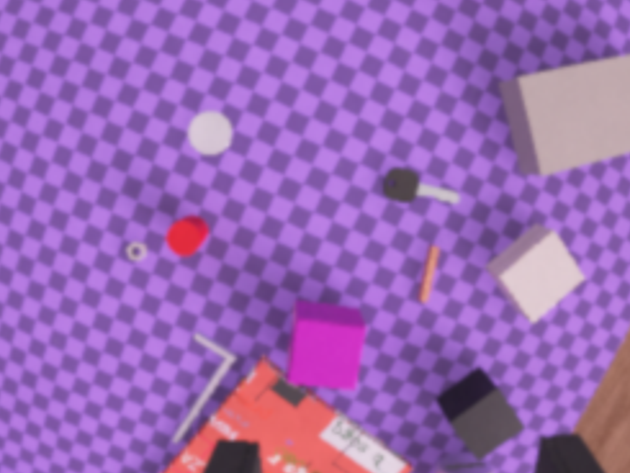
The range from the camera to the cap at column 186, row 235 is 29 centimetres.
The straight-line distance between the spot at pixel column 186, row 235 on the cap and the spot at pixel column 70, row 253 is 8.4 centimetres.
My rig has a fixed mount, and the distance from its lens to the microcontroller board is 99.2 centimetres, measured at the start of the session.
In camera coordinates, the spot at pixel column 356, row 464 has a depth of 33.6 centimetres.
